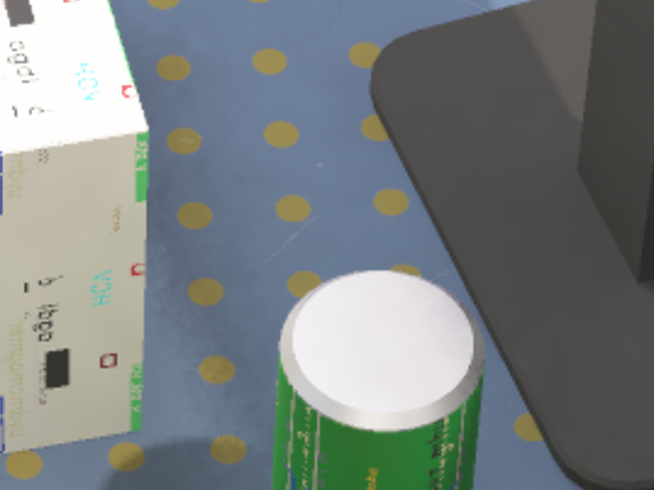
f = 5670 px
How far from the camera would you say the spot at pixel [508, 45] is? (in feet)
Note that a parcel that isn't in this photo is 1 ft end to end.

approx. 6.7 ft

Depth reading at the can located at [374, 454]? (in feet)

approx. 5.9 ft

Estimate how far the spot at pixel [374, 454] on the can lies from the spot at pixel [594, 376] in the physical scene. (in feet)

approx. 0.5 ft

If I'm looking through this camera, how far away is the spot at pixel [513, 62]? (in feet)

approx. 6.7 ft

